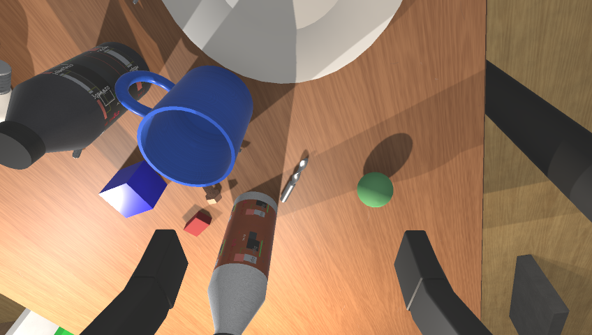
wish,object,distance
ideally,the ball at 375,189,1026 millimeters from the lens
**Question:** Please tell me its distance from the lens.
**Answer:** The camera is 335 millimeters from the ball at 375,189.

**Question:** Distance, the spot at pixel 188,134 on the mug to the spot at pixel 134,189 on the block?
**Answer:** Around 101 millimeters, point to point.

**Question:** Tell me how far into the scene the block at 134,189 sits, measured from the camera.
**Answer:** Maybe 346 millimeters.

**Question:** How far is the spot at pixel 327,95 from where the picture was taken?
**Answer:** About 308 millimeters.

